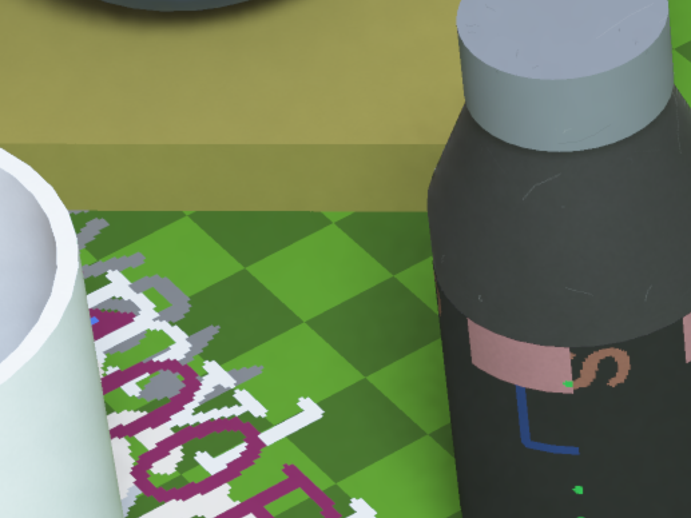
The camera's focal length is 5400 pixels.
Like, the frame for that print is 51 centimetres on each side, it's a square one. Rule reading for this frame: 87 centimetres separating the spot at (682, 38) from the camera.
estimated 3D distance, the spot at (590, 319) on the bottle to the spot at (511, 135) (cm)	3
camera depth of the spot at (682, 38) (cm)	87
